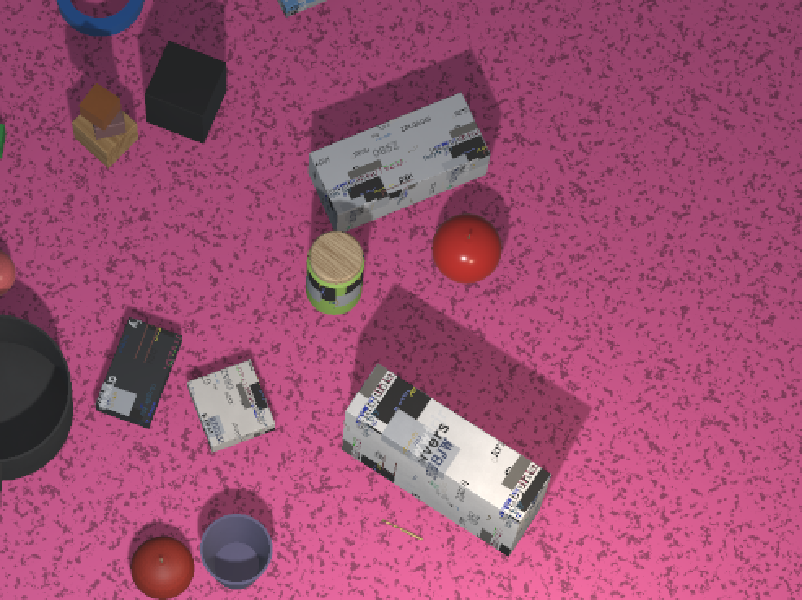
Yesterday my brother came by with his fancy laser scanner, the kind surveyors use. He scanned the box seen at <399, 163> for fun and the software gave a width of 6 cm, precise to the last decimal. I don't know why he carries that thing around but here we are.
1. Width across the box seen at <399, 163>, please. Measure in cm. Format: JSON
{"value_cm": 6}
